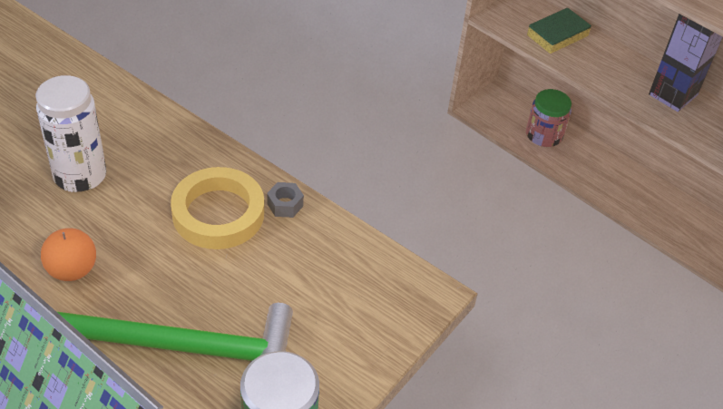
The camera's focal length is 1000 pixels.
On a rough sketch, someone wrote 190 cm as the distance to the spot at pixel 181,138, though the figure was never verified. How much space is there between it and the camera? ~129.2 cm
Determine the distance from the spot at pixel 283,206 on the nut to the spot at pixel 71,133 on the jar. ~25.8 cm
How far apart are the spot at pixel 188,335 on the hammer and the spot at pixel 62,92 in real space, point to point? ~31.4 cm
